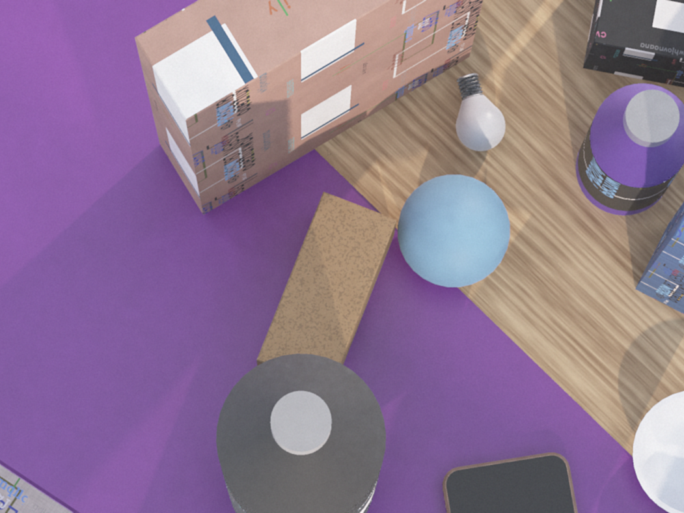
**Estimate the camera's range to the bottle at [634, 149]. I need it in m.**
1.65 m

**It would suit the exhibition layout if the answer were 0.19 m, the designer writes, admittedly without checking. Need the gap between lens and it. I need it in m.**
1.65 m

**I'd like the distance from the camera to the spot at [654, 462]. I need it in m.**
1.74 m

